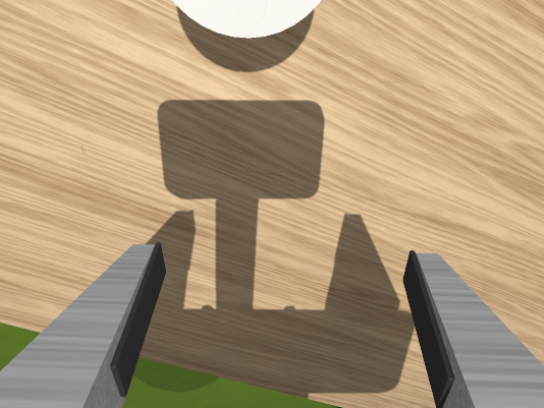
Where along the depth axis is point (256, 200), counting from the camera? 19.2 centimetres
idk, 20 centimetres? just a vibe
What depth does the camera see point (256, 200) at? 19.2 centimetres
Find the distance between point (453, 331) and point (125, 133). 13.4 centimetres
